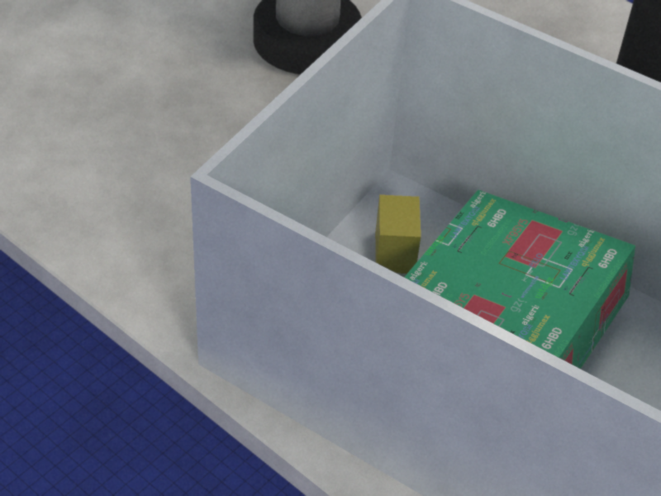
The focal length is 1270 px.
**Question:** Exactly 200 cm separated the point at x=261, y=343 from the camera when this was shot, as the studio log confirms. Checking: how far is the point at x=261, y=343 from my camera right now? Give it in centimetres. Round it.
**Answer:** 200 cm

